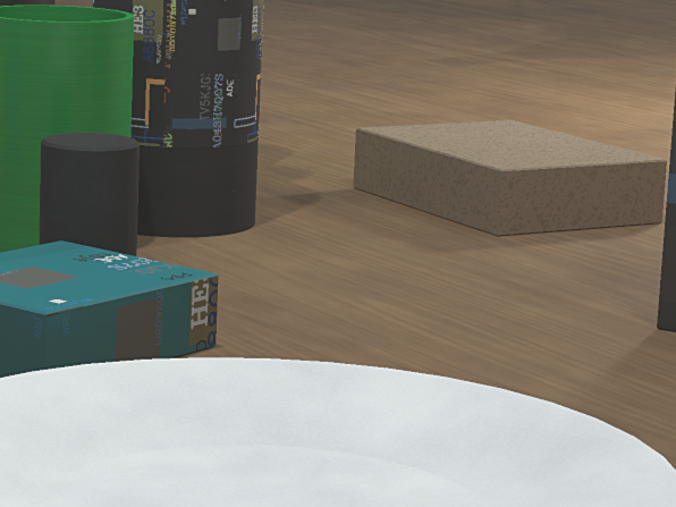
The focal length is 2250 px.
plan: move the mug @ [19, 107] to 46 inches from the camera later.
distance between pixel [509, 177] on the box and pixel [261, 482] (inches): 16
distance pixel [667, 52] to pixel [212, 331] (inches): 41
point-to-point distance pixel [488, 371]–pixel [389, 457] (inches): 5
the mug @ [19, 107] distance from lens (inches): 36
